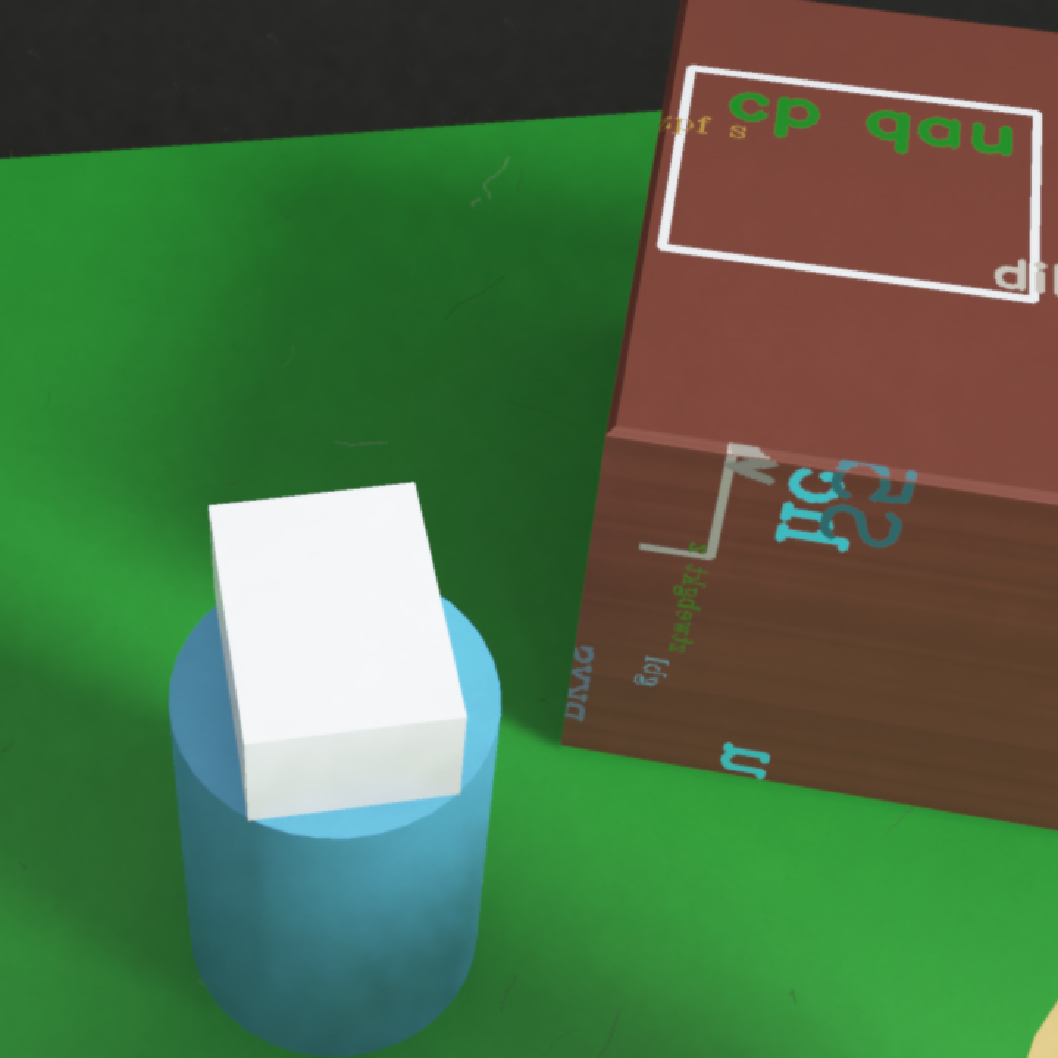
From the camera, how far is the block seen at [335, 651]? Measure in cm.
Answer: about 20.3 cm
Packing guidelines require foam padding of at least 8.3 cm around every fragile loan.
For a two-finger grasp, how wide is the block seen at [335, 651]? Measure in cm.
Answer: about 2 cm
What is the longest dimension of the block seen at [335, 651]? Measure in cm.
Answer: about 2.9 cm
